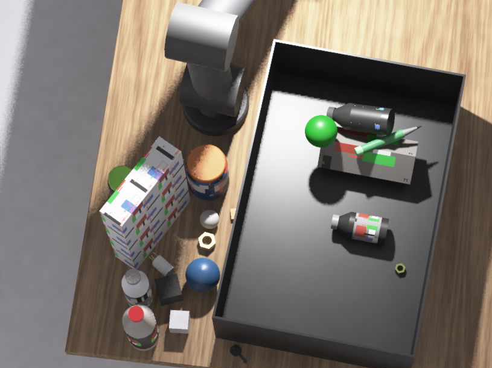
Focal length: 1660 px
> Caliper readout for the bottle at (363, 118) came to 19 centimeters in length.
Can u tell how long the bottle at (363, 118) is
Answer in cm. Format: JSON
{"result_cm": 19}
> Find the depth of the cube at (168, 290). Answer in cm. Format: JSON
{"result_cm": 456}
